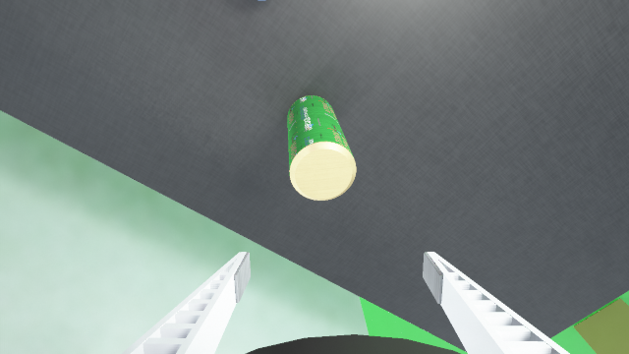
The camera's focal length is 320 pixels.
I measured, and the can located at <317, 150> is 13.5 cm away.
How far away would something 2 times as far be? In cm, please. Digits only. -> 27
